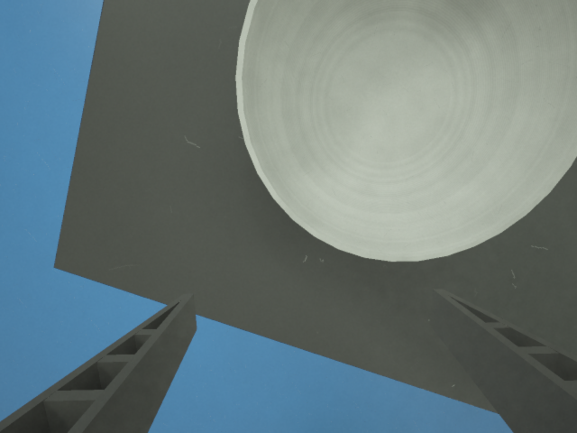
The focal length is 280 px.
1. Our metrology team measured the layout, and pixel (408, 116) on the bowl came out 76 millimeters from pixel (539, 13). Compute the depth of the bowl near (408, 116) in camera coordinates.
Around 181 millimeters.
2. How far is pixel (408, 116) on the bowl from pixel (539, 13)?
76 millimeters.
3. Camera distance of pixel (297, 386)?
Around 1342 millimeters.
